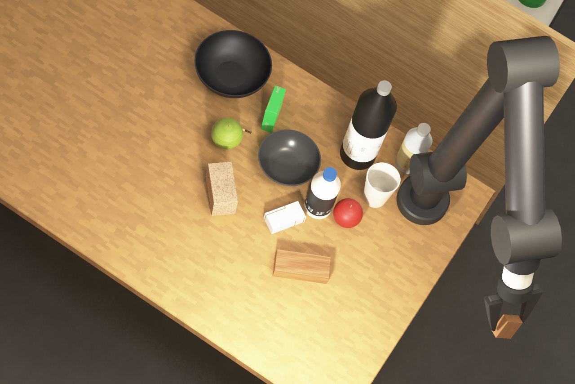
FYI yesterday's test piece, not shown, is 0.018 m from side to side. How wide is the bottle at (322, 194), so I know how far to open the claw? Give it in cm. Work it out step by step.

Depth ~ 274.5 cm
Endpoints: (309, 188), (336, 197)
Apparent size = sqrt((336 - 309)**2 + (197 - 188)**2) = 28 px
Focal length ~ 1220 px
Physical size = depth * apparent size / focal length = 274.5 * 28 / 1220 = 6.3 cm
